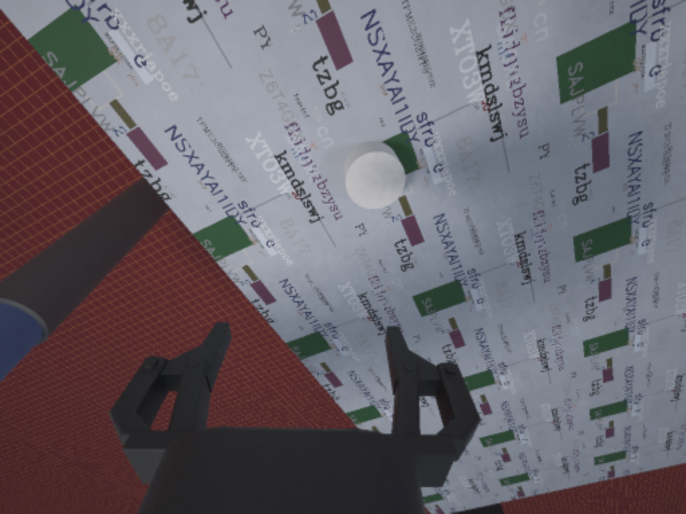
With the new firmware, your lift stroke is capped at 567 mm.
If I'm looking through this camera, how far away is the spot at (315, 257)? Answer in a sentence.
Along the camera's viewing axis, the spot at (315, 257) is 410 mm out.
